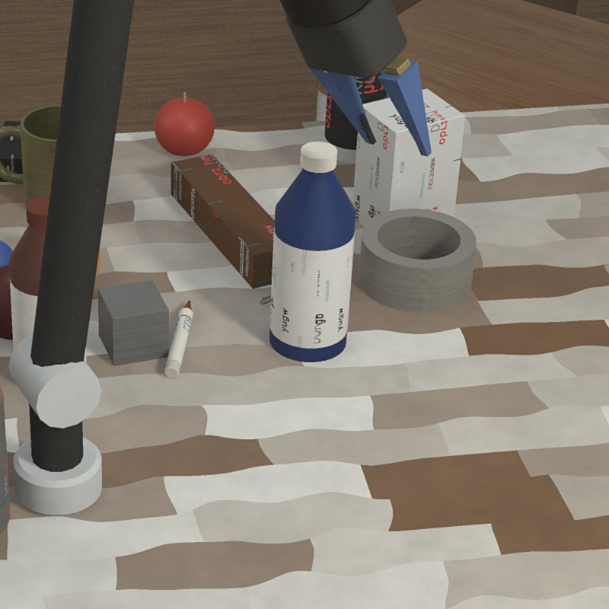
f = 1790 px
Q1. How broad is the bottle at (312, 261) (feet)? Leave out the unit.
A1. 0.2

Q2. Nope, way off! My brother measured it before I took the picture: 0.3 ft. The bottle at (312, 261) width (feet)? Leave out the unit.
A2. 0.3

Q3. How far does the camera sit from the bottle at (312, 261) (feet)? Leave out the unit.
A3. 6.7

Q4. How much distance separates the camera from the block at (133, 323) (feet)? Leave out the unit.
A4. 6.9

